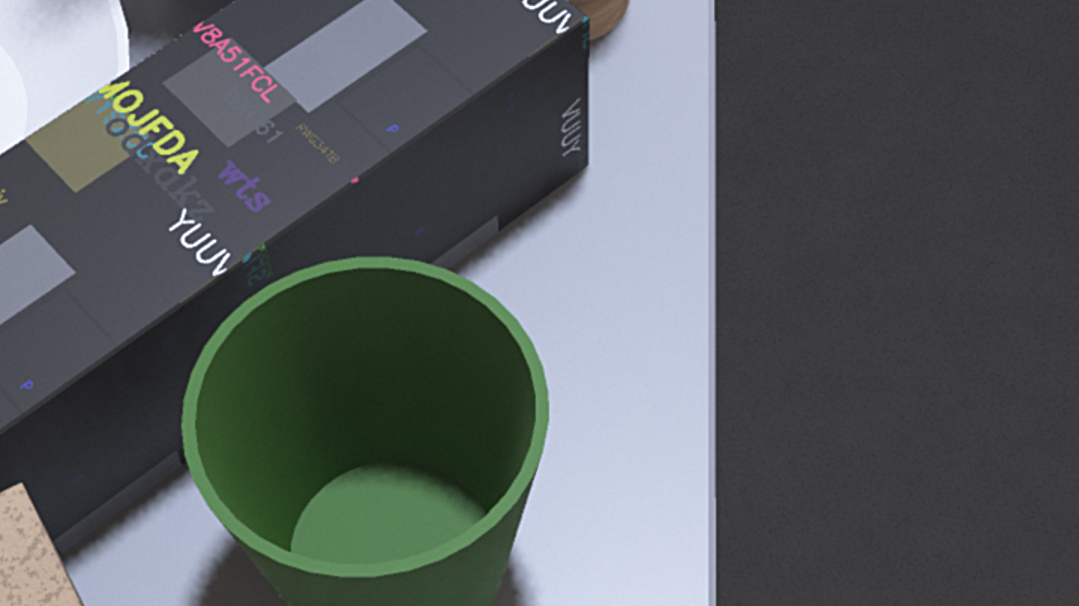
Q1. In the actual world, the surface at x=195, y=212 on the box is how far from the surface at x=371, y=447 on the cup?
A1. 0.077 m

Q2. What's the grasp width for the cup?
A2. 0.081 m

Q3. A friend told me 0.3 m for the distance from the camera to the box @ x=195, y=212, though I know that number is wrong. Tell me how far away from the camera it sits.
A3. 0.503 m

